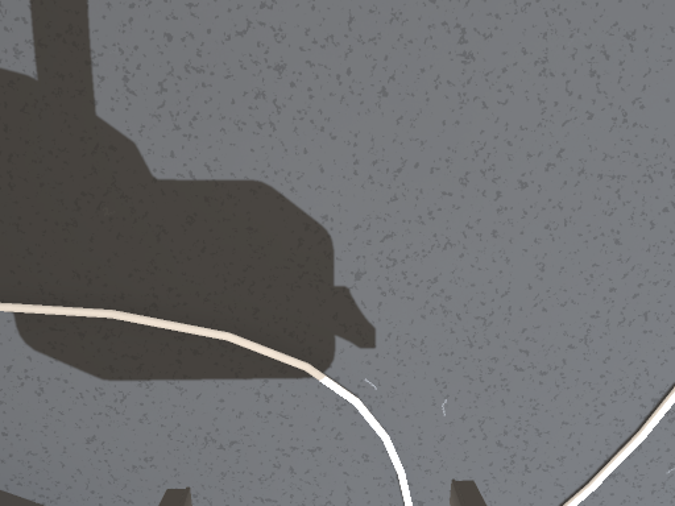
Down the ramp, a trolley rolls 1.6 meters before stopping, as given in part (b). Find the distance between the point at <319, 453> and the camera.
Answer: Approx. 0.186 meters.
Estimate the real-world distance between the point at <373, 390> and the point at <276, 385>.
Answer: Approx. 0.039 meters.
